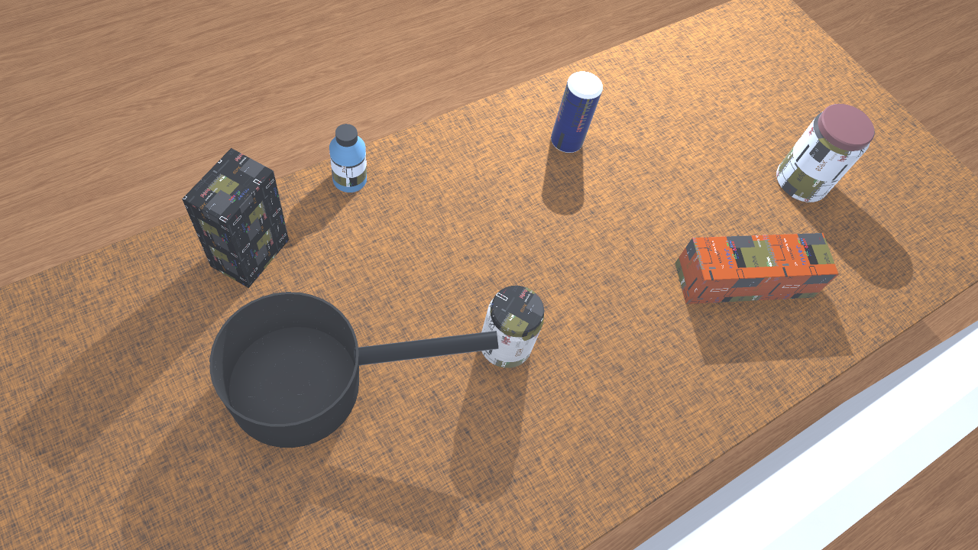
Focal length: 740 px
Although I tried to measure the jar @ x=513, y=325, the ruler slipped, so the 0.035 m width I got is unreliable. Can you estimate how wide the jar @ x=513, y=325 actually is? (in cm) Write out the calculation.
Depth: about 91.4 cm
Endpoints: (486, 315), (536, 337)
Apparent size = sqrt((536 - 486)^2 + (337 - 315)^2) = 55 px
Actual size = depth * apparent size / focal length = 91.4 * 55 / 740 = 6.8 cm
